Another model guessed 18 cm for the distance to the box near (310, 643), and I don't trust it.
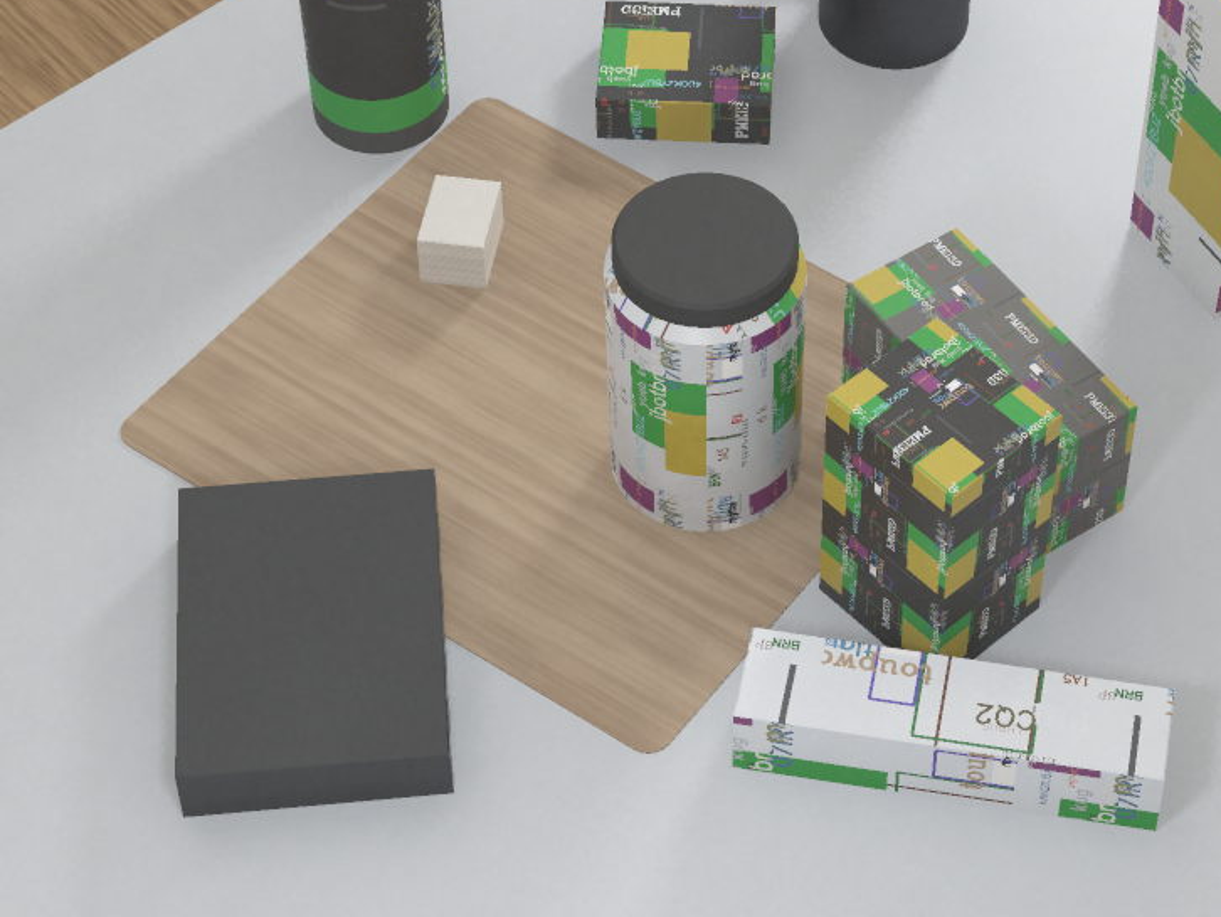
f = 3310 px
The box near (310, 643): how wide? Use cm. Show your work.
Distance from the camera: about 139.7 cm
Opposite edges: (176, 650), (445, 635)
Apparent span = sqrt((445 - 176)^2 + (650 - 635)^2) = 269 px
True span = distance from the camera * apparent span / focal length = 139.7 * 269 / 3310 = 11.4 cm
